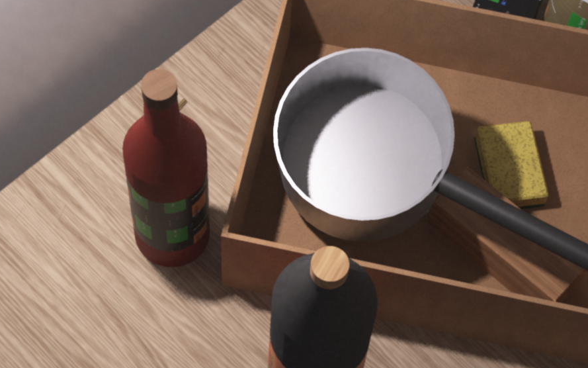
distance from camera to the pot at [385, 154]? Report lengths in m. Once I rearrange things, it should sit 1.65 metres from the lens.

It's about 1.53 metres away.

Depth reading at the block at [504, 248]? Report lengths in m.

1.49 metres.

